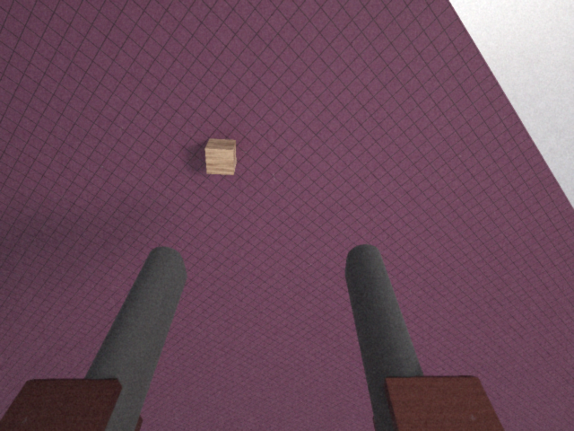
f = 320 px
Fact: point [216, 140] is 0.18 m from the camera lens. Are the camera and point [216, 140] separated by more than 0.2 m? No.
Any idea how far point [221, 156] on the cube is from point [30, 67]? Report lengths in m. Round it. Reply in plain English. The straight-line distance between point [221, 156] on the cube and point [30, 67] is 0.1 m.
